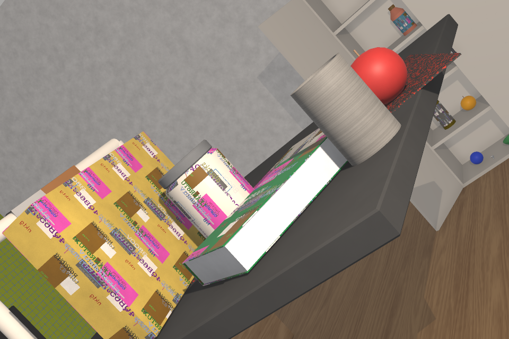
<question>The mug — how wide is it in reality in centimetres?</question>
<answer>6.4</answer>
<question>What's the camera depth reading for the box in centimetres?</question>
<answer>70.2</answer>
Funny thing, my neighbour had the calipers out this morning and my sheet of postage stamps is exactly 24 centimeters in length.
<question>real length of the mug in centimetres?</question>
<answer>9.9</answer>
